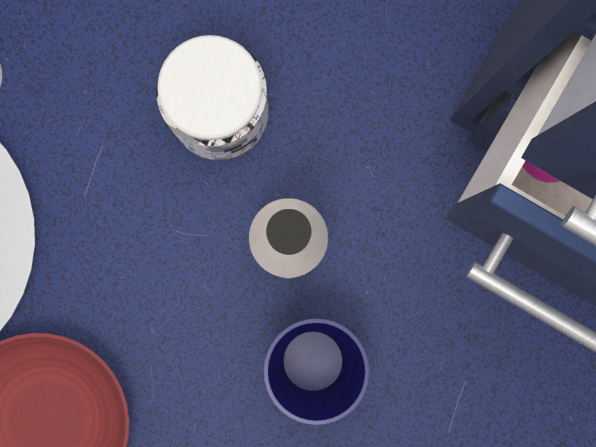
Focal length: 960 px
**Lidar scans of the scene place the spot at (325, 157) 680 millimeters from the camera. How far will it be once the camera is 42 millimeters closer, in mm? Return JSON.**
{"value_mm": 638}

